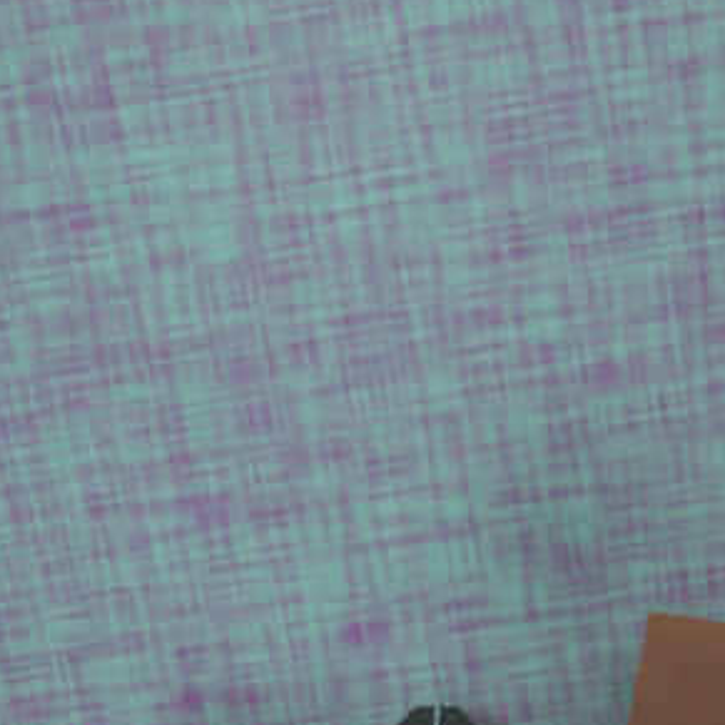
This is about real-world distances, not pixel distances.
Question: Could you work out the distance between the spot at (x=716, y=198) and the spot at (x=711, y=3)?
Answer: They're about 40 mm apart.

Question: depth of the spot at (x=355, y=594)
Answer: Maybe 177 mm.

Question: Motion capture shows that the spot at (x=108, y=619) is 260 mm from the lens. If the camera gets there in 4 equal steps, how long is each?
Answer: That comes to 65 mm.

